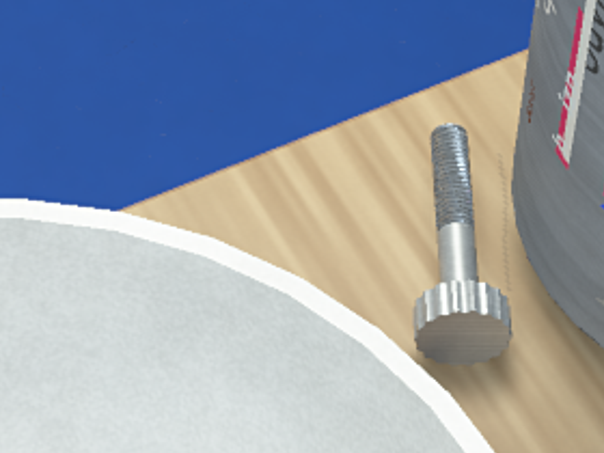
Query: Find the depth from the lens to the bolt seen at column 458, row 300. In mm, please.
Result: 351 millimeters
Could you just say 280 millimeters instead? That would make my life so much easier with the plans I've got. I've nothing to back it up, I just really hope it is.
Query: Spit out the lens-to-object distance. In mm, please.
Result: 351 millimeters
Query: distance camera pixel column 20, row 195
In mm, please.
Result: 1401 millimeters
